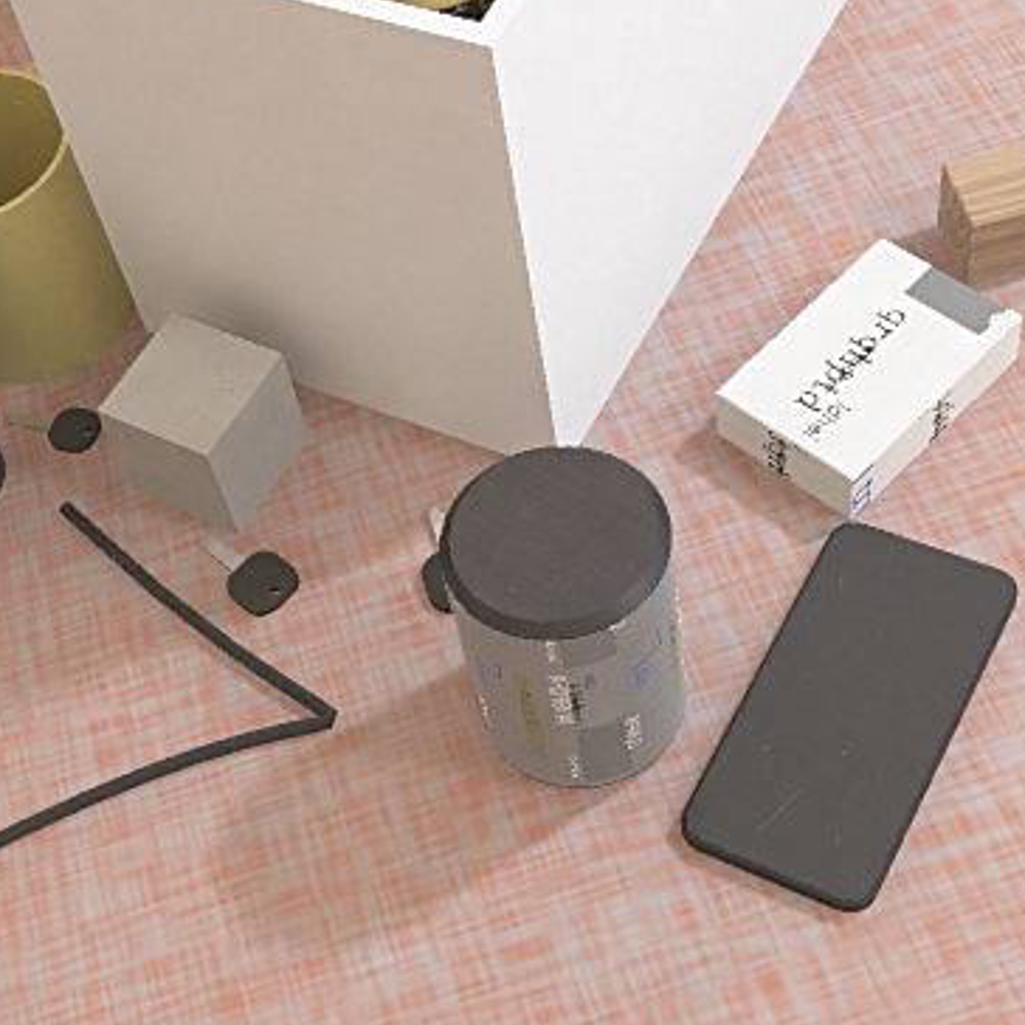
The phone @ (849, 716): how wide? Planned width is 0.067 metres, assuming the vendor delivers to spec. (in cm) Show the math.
Depth: about 69.0 cm
Endpoints: (760, 668), (941, 754)
Apparent size = sqrt((941 - 760)^2 + (754 - 668)^2) = 200 px
Focal length: about 2000 px
True size = depth * apparent size / focal length = 69.0 * 200 / 2000 = 6.9 cm
